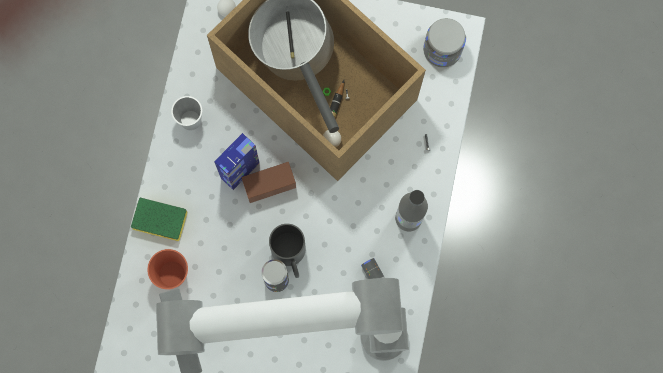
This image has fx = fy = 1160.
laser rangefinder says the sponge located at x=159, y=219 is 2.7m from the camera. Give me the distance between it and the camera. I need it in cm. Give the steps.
Depth ≈ 270.0 cm, as given
No estimate is needed, so the answer is 270.0 cm.
